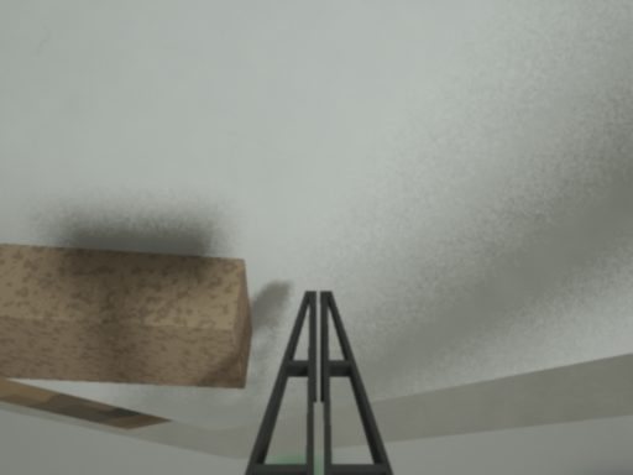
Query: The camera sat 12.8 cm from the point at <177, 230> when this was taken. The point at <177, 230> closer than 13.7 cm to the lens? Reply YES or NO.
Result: YES
